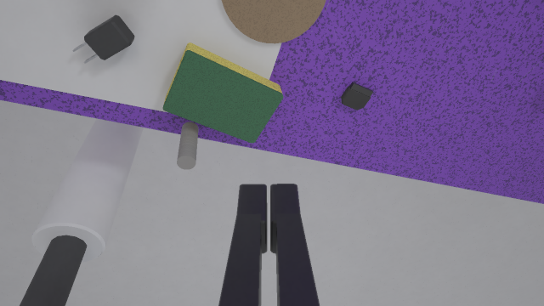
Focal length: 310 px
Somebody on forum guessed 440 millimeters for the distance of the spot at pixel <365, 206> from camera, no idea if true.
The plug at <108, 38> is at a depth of 272 millimeters.
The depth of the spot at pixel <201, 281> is 2257 millimeters.
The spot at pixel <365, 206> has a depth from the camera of 1981 millimeters.
